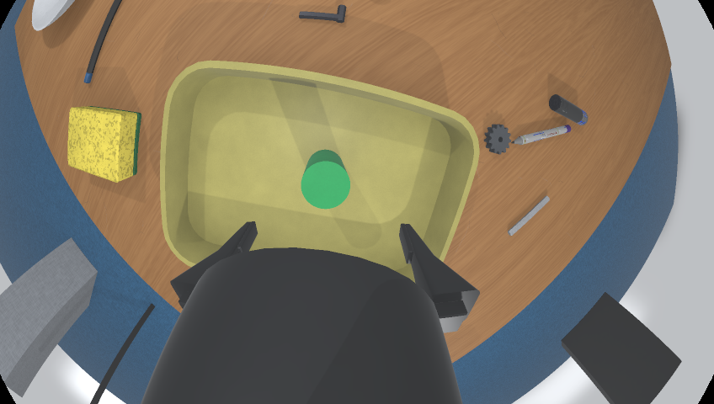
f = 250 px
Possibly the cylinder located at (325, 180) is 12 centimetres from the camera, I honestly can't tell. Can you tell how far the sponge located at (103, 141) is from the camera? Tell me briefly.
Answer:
13.8 centimetres, roughly.
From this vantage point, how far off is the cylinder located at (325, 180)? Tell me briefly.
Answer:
It's about 15.2 centimetres away.
